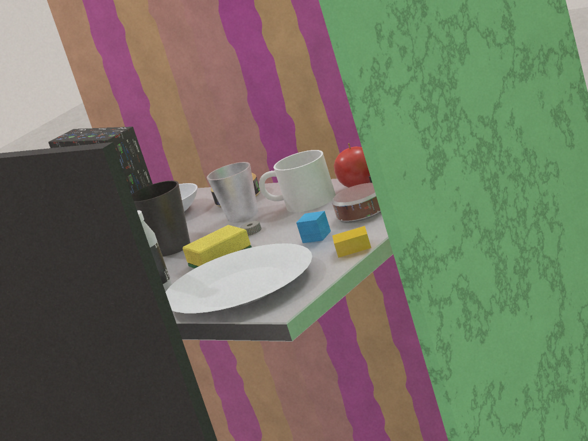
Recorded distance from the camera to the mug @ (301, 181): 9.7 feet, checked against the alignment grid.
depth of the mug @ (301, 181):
9.7 feet
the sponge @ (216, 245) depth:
9.2 feet
